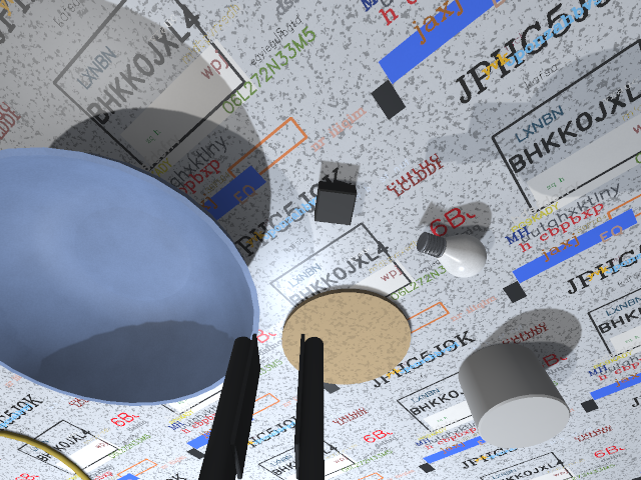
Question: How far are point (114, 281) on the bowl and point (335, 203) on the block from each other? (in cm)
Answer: I'd say 14.7 cm.

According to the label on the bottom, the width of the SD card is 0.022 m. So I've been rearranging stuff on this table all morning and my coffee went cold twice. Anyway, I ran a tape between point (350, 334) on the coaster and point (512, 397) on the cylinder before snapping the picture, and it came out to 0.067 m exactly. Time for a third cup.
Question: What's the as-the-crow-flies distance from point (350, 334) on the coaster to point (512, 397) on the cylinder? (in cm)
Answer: 6.7 cm

